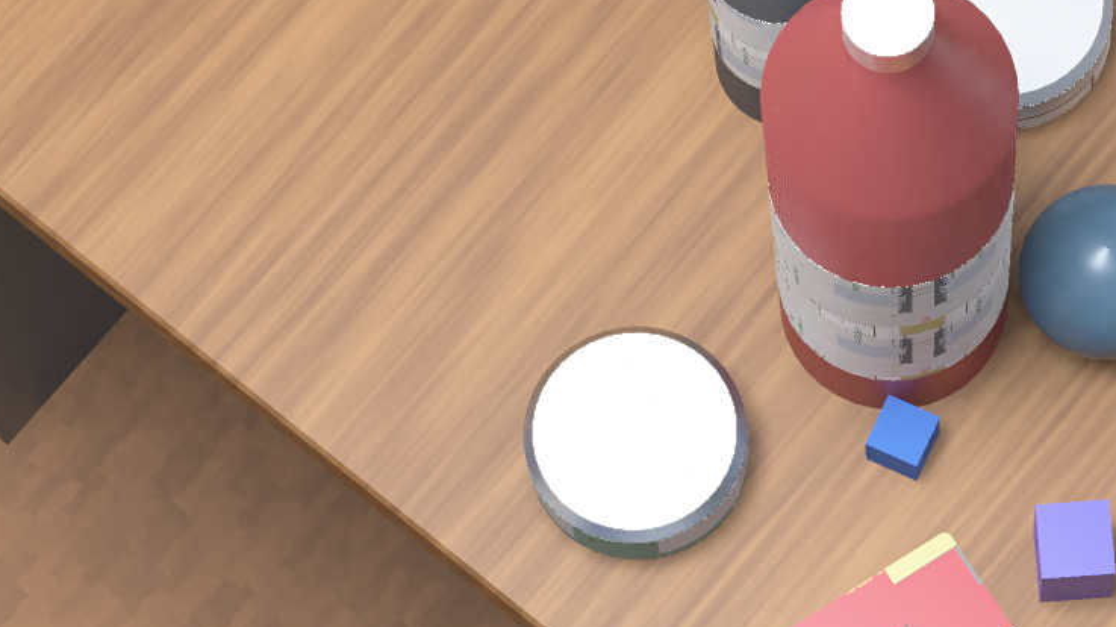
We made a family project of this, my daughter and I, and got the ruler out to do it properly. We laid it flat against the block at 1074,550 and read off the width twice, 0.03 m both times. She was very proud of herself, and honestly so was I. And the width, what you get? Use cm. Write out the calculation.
Physical size = 3.0 cm (given)
There's nothing to calculate: the width is 3.0 cm.
